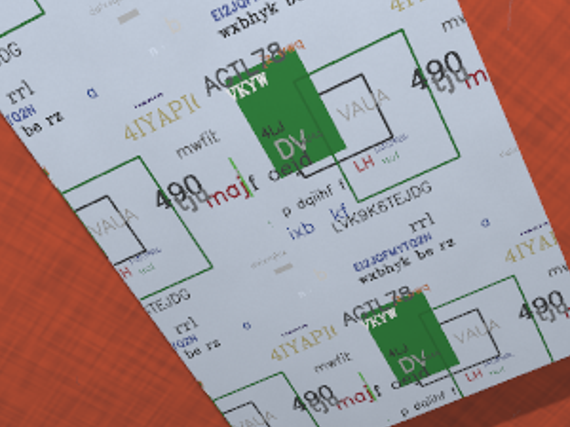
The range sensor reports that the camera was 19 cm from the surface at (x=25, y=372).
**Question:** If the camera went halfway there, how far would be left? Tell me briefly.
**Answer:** That comes to 9.5 cm.

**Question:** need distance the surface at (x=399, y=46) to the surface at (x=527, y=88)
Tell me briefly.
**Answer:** I get 3.2 cm.

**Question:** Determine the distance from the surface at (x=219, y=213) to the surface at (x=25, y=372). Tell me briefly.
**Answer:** 7.7 cm

